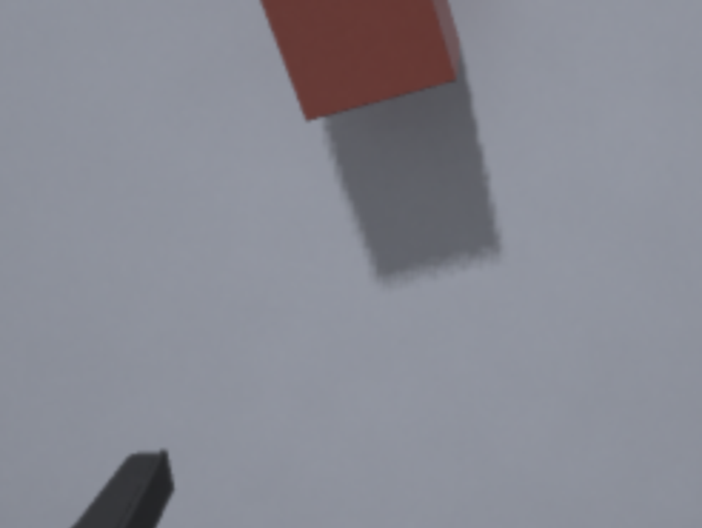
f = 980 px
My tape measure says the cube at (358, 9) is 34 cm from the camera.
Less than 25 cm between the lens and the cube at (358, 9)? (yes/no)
No.

